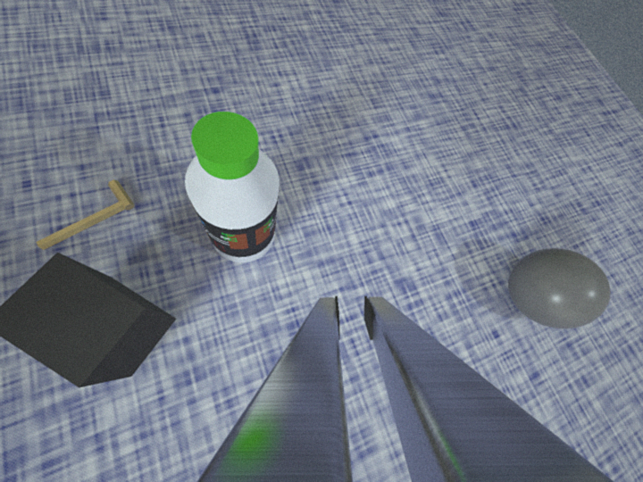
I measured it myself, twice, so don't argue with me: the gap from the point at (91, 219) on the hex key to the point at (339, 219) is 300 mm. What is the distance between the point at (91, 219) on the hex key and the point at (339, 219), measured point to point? 300 mm.
